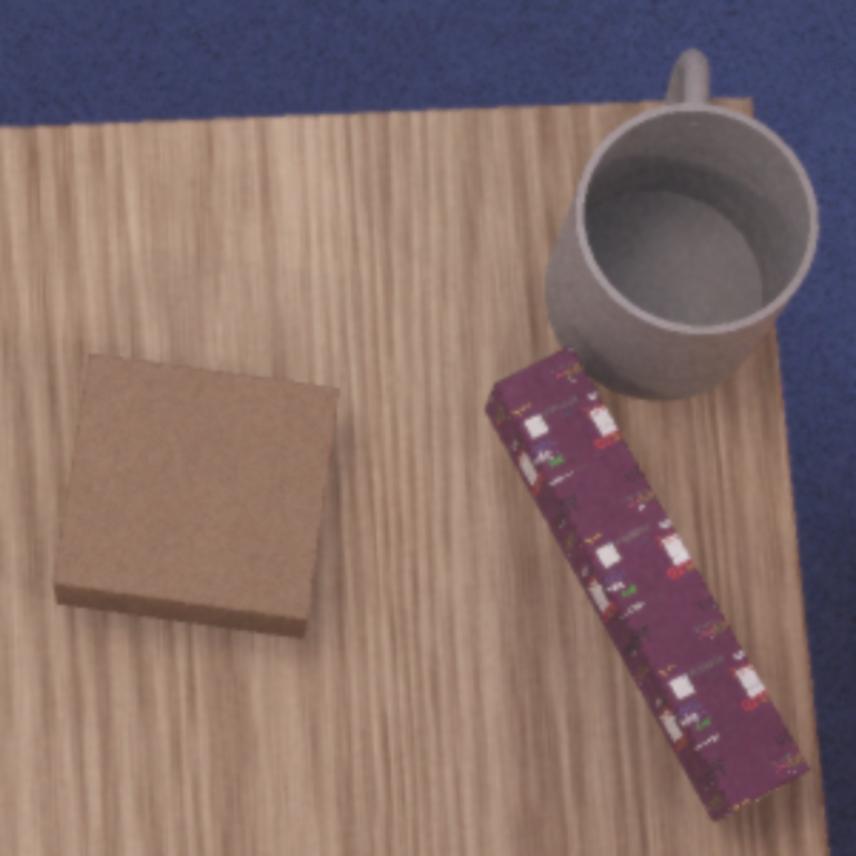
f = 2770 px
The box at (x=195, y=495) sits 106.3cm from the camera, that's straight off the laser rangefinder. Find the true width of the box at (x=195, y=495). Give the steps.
Depth ≈ 106.3 cm (your figure)
Opposite edges: (70, 477), (321, 513)
Apparent size = √((321 − 70)² + (513 − 477)²) = 254 px
True size = depth × apparent size ÷ focal length = 106.3 × 254 ÷ 2770 = 9.7 cm
